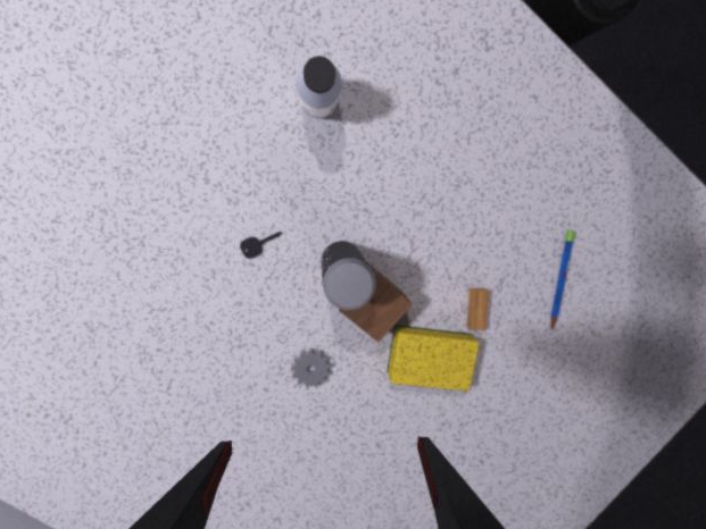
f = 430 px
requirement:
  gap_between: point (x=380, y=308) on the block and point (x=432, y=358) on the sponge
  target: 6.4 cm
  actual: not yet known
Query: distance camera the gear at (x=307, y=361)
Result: 56.5 cm.
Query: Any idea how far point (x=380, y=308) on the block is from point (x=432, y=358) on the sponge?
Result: 11 cm.
